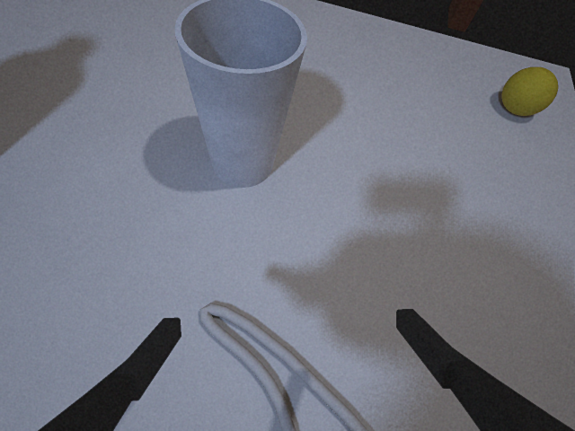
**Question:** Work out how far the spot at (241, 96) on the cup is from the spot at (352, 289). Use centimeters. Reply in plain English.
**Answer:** Approximately 13.7 cm.

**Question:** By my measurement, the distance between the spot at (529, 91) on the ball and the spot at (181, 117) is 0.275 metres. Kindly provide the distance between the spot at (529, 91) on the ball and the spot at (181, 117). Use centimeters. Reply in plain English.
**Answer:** It comes to 27.5 cm.

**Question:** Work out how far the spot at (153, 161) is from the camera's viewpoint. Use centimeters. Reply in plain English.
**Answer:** That's 23.5 cm.

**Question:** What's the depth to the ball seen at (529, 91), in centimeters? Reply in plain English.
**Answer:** It's 27.4 cm away.

